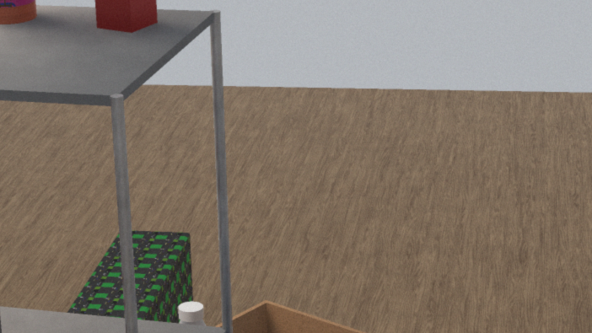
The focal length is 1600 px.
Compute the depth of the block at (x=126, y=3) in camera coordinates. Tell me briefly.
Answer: The block at (x=126, y=3) has a depth from the camera of 52 in.
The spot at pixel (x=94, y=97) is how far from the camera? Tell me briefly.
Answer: The spot at pixel (x=94, y=97) is at a depth of 46 in.
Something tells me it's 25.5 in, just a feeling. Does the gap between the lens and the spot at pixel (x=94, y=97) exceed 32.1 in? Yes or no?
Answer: yes
